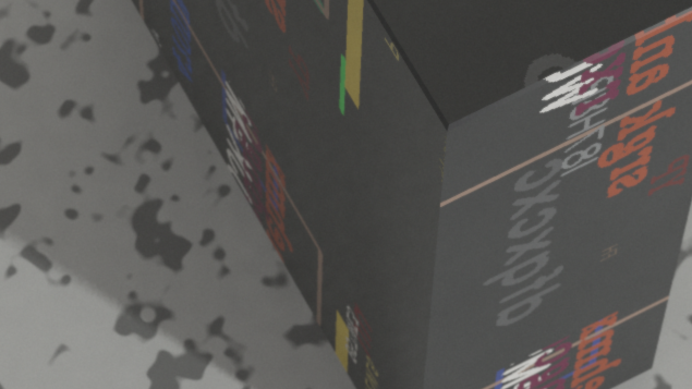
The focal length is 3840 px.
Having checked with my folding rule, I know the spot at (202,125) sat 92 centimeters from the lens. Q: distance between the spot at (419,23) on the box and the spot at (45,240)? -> roughly 21.4 centimeters
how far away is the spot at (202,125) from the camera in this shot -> 92 centimeters
